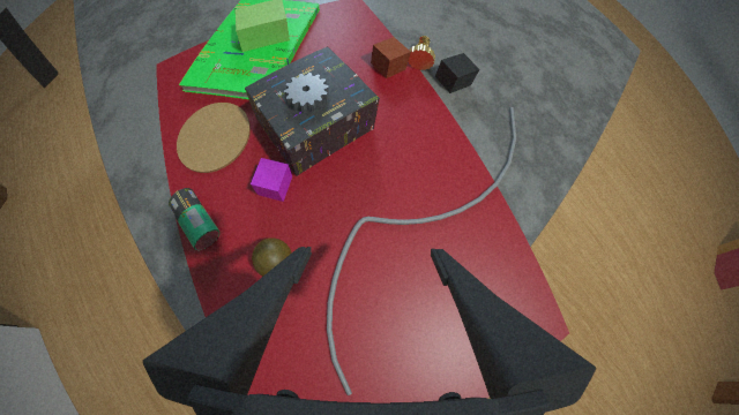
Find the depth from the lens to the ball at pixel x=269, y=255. Approximately 26 centimetres.
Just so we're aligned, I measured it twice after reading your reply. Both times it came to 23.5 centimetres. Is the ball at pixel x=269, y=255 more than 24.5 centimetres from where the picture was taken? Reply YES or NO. NO.
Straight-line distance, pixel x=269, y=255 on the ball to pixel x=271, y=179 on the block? Approximately 7.1 centimetres.
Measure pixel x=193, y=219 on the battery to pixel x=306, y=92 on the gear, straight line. Approximately 15.3 centimetres.
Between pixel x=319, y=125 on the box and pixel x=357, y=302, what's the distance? Approximately 16.1 centimetres.
